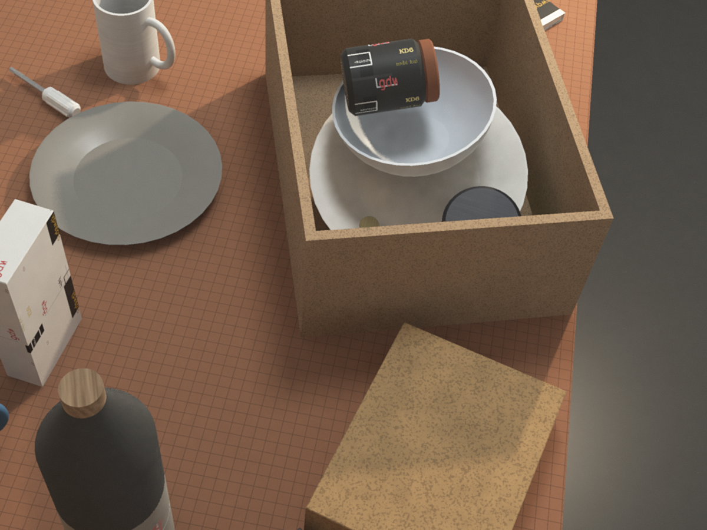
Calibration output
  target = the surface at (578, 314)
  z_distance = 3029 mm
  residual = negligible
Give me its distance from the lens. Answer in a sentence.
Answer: No need to estimate: it's 3029 mm.
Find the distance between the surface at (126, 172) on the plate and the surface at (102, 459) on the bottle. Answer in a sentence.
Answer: I get 756 mm.
